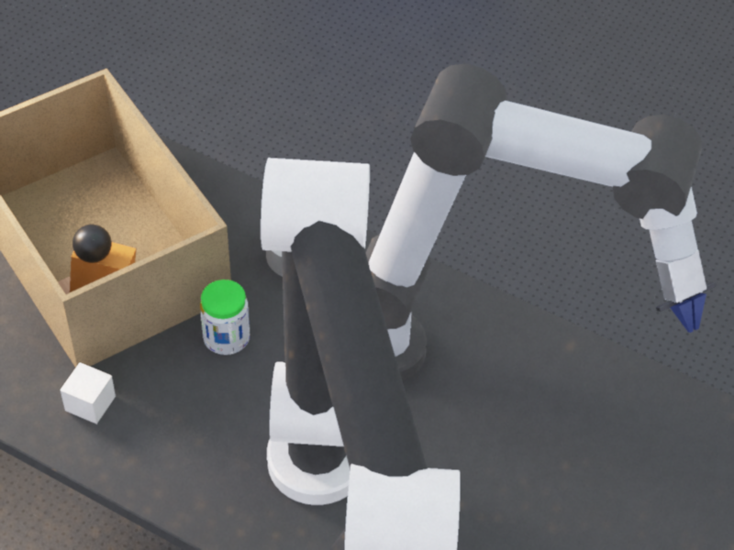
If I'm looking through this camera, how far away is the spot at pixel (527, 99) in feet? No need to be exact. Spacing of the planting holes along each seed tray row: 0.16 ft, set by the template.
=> 12 ft
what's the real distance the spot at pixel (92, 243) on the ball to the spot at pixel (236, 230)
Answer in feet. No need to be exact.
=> 1 ft
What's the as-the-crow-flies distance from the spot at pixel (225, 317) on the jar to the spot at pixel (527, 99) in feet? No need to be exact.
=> 5 ft
